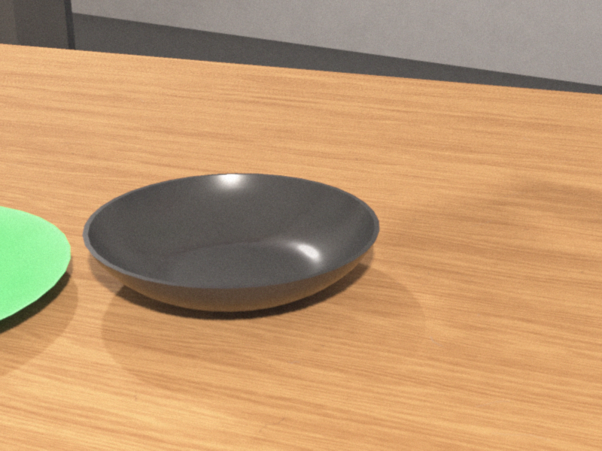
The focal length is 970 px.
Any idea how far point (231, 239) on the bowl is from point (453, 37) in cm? About 370.7cm
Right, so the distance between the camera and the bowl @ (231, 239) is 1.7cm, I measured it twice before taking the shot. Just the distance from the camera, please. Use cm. About 61.3cm, going by the photo. Is 1.7cm a typo?
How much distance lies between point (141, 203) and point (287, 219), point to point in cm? About 9.2cm
